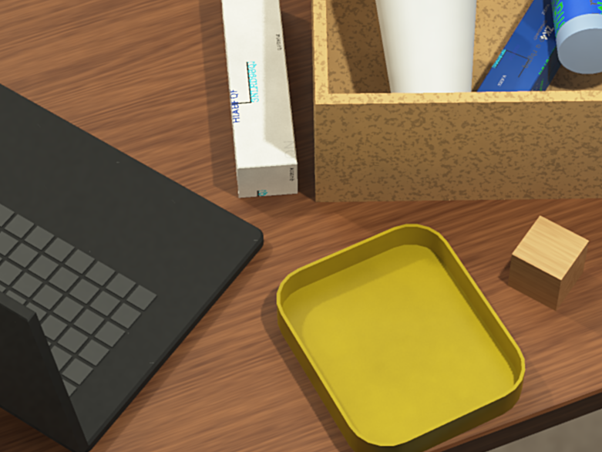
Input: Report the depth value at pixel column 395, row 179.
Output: 159 cm.
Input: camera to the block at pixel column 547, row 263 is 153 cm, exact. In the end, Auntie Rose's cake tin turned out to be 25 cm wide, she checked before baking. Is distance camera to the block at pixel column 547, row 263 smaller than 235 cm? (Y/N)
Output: Y.
